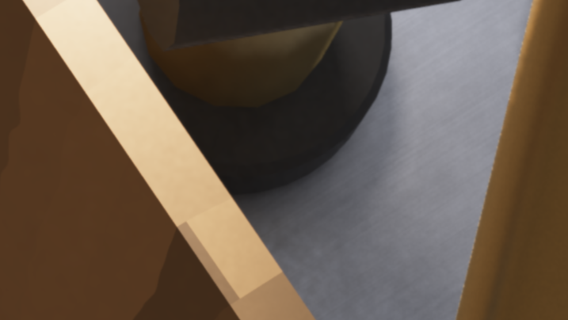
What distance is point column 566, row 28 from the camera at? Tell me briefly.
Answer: Point column 566, row 28 sits 34.6 cm from the camera.
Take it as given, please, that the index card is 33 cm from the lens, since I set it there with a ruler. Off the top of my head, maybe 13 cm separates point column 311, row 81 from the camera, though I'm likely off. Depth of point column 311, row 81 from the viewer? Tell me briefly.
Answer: Along the camera's viewing axis, point column 311, row 81 is 92.9 cm out.
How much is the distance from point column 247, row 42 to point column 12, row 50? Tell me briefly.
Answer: Taking depth into account, point column 247, row 42 and point column 12, row 50 are 11.1 cm apart.
